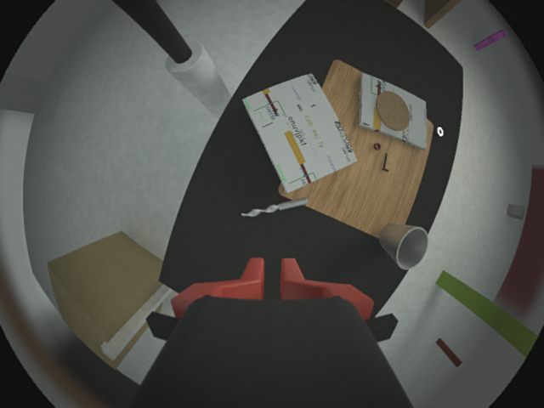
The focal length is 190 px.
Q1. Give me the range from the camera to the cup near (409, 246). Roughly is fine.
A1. Approximately 11 inches.

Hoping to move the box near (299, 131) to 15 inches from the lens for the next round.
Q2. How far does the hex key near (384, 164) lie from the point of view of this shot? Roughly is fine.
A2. Approximately 12 inches.

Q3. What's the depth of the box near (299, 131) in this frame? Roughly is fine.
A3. Approximately 10 inches.

